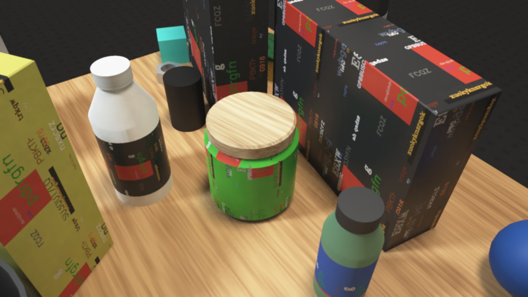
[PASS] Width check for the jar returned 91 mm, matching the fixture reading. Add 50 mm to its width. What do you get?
141 mm
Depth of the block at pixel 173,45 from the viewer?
654 mm
